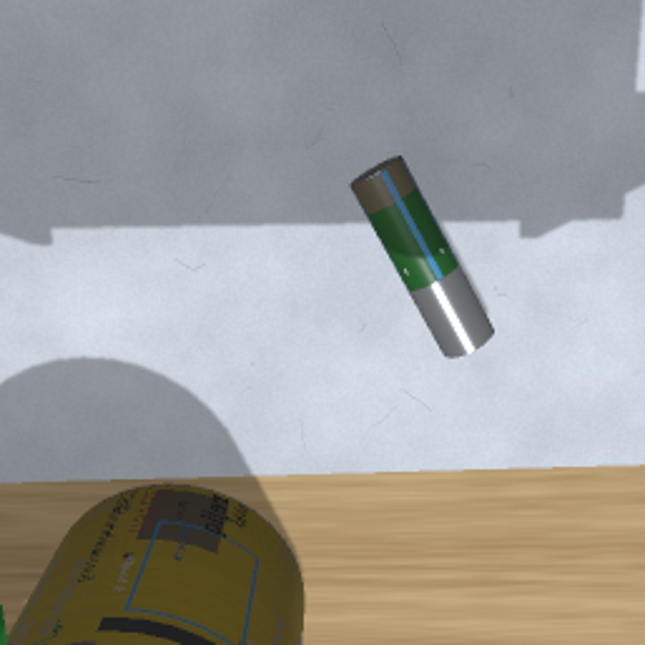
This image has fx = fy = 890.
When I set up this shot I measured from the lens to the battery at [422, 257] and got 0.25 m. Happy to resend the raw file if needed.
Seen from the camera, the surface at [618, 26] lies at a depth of 0.247 m.
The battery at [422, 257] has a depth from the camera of 0.25 m.
